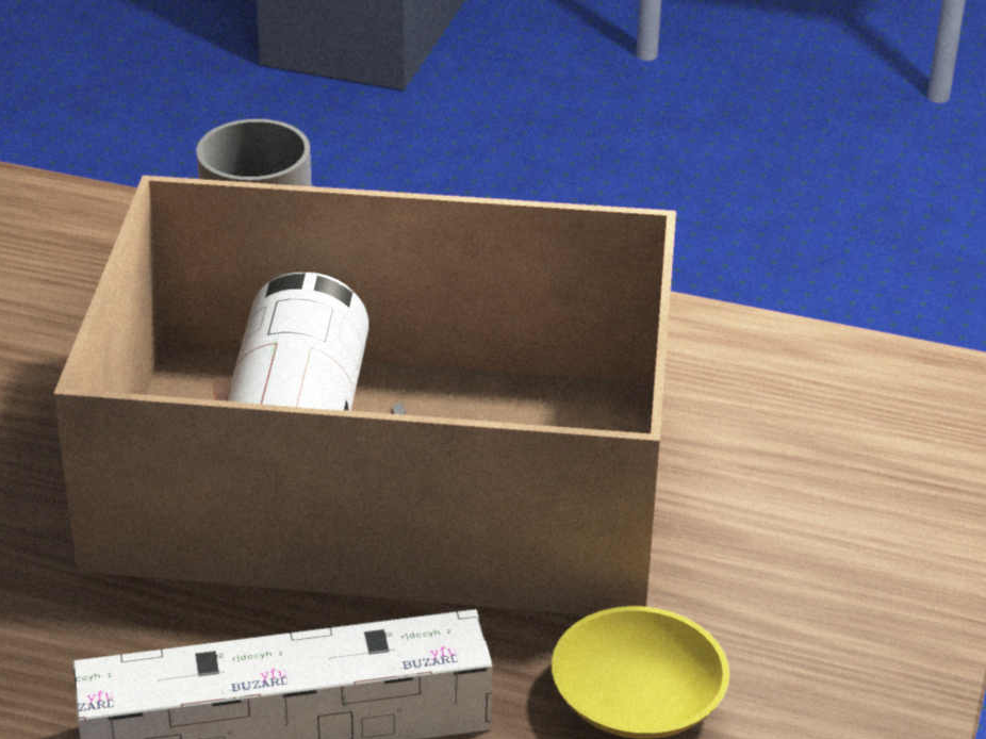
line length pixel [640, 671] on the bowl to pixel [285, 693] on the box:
18.6 centimetres
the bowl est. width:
8.6 centimetres
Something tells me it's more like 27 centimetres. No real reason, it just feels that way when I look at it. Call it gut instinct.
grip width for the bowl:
8.6 centimetres
